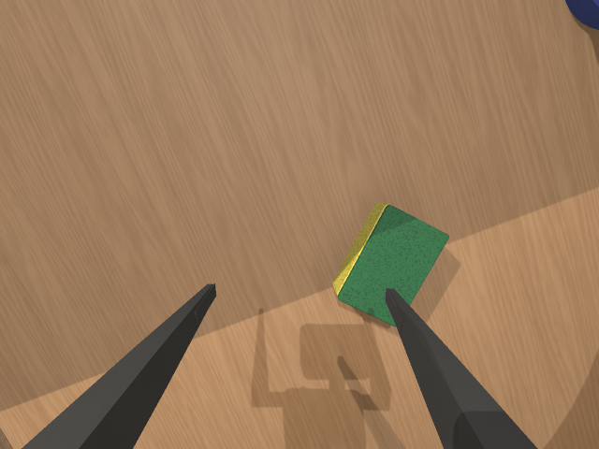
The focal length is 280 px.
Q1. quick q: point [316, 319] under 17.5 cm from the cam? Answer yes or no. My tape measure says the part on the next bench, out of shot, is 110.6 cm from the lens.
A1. no

